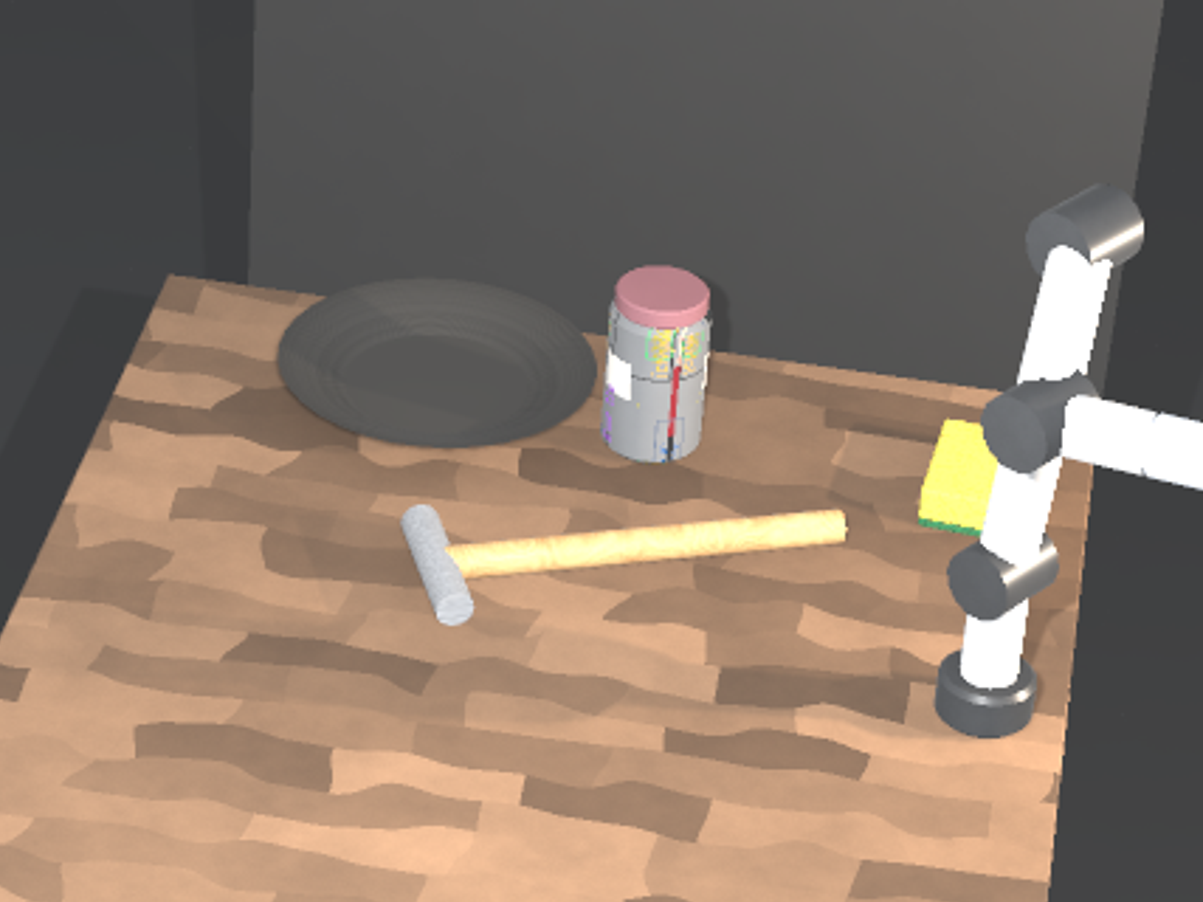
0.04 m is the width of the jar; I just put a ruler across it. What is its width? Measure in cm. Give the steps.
Physical span ≈ 4.0 cm (from the question)
No estimate is needed, so the answer is 4.0 cm.
